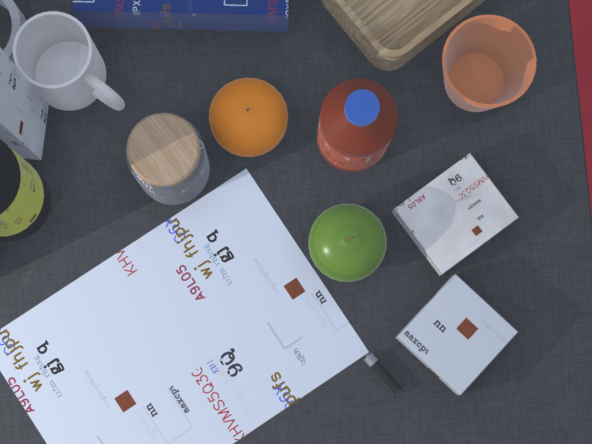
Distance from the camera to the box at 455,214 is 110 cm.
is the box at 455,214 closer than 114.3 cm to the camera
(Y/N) Y.
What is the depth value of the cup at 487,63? 113.7 cm.
